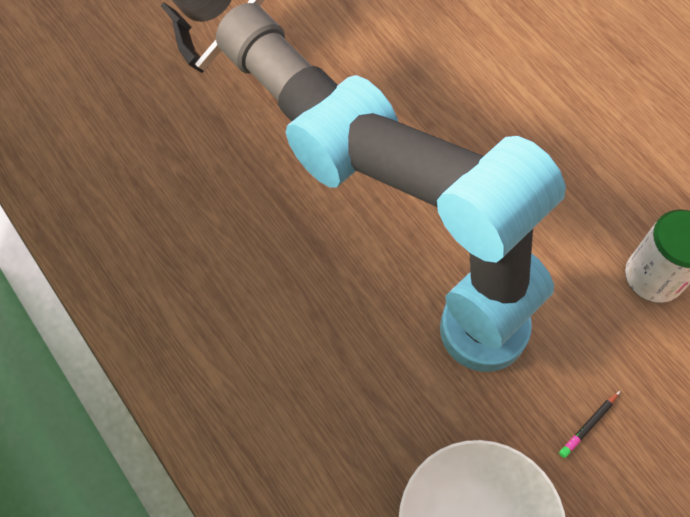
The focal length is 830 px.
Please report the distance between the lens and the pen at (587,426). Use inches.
around 36.9 inches

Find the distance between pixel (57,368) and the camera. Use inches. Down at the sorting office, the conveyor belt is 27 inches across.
around 63.1 inches

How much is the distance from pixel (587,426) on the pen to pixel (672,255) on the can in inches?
around 8.4 inches

